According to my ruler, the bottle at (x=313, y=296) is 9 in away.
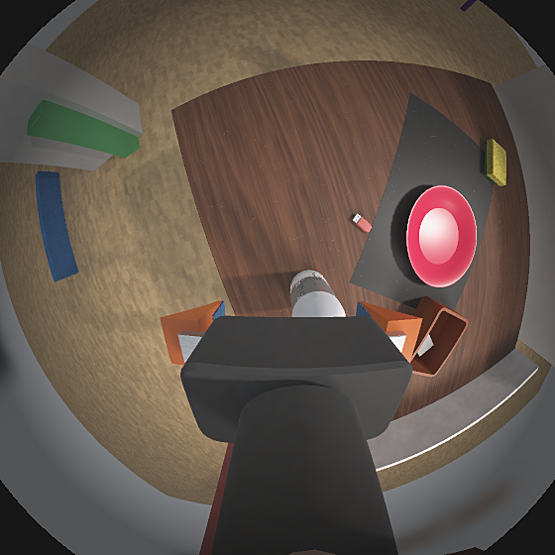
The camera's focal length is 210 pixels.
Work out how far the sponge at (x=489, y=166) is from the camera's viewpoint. 9.8 in.
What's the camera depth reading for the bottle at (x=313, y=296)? 9 in.
